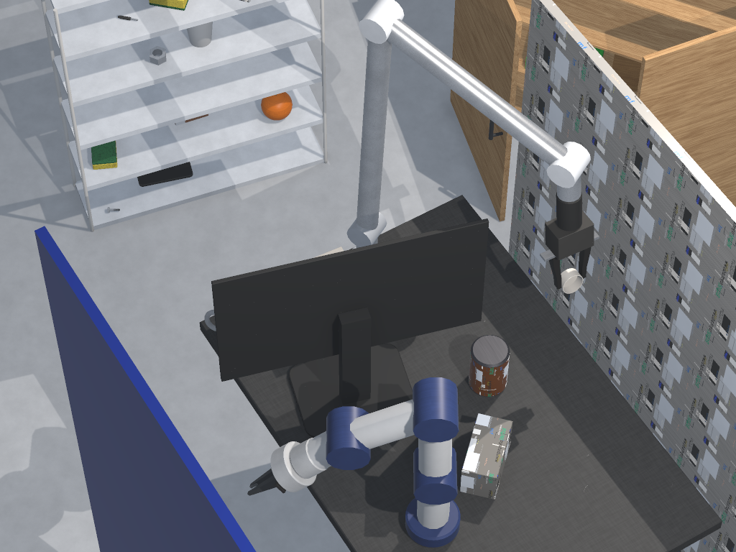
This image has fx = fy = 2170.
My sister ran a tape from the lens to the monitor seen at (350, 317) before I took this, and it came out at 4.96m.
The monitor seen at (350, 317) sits 4.96m from the camera.
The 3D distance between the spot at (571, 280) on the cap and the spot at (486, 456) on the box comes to 0.45m.
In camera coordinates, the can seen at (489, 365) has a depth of 5.14m.
